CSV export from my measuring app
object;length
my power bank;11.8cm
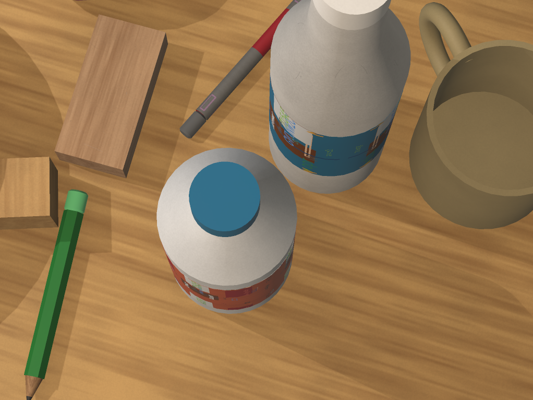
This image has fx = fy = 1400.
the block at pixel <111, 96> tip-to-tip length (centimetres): 7.8
